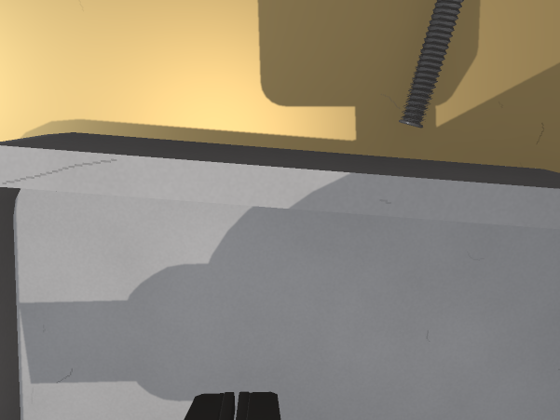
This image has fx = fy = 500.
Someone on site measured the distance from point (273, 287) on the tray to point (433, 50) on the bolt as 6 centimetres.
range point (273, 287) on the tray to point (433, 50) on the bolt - 6 centimetres
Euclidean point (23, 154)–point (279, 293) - 6 centimetres
